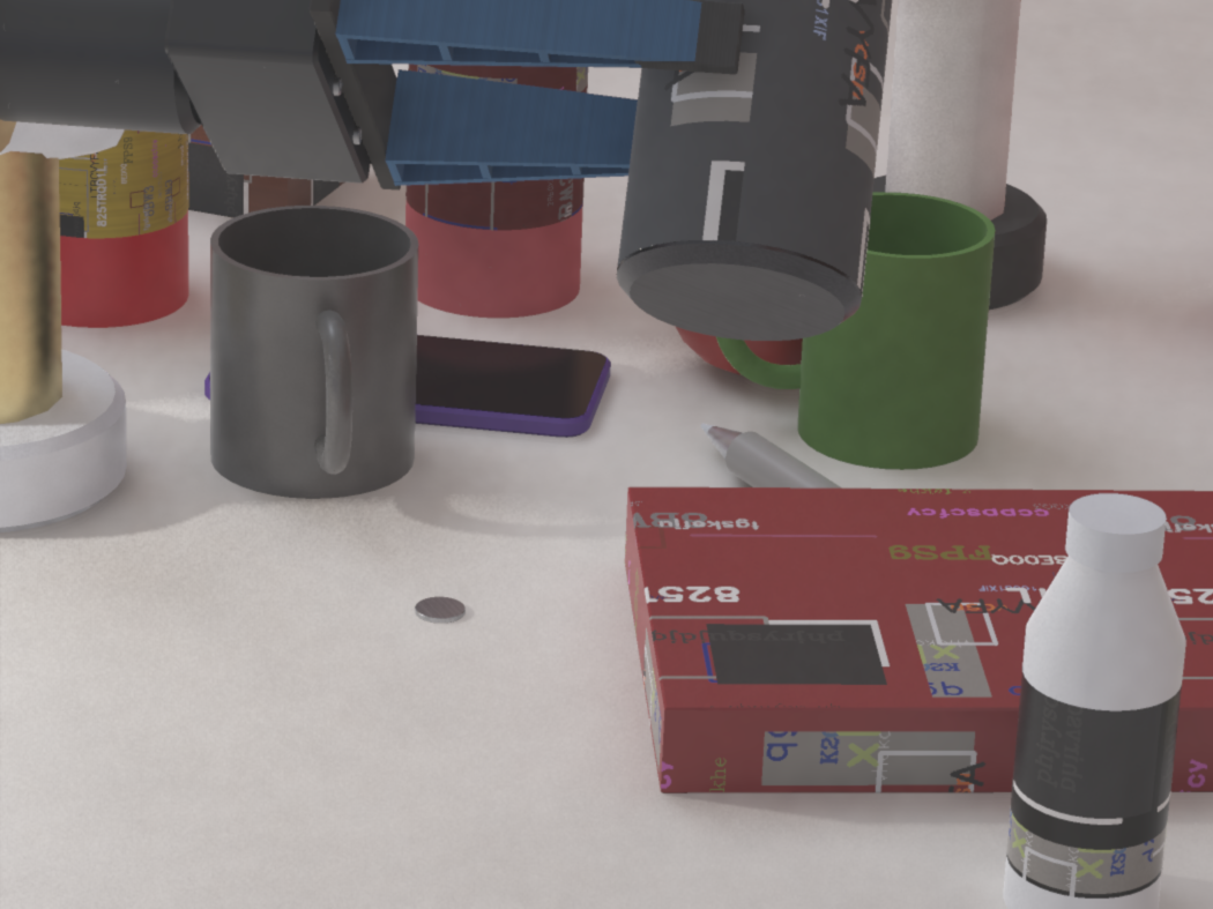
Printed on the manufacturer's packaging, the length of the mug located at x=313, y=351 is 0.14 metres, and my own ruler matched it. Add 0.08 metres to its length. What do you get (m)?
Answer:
0.22 metres
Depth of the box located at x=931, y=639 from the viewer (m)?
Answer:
1.68 metres
